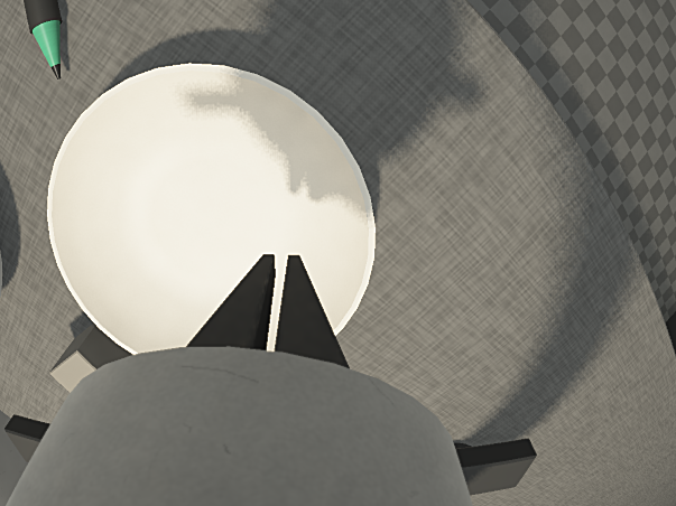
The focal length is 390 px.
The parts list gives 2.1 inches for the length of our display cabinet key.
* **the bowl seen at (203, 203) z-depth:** 7.8 inches
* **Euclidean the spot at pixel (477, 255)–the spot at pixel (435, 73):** 4.2 inches
